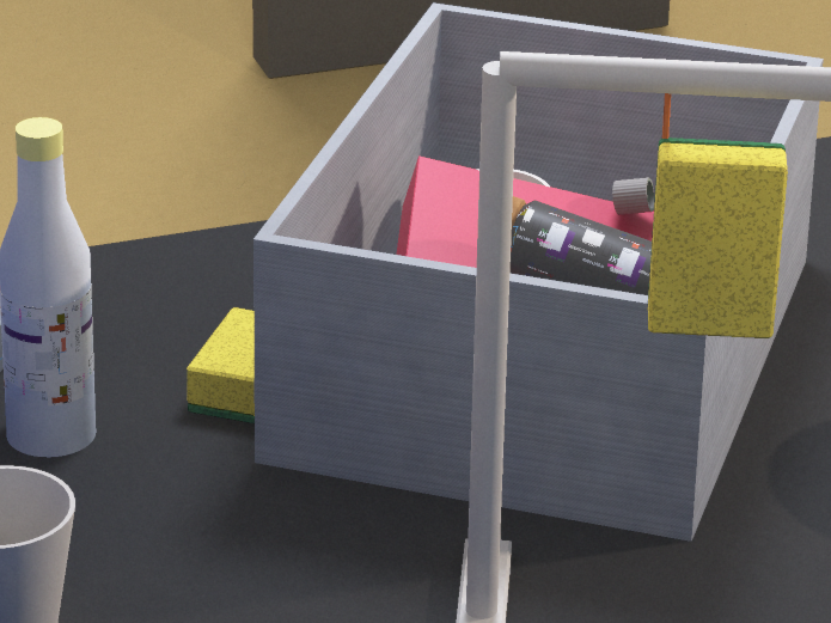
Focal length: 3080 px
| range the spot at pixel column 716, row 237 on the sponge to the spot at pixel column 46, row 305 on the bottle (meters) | 0.5 |
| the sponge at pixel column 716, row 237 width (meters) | 0.07 |
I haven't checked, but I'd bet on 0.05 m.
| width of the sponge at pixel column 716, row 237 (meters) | 0.07 |
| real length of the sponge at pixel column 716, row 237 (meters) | 0.12 |
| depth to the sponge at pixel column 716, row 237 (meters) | 1.74 |
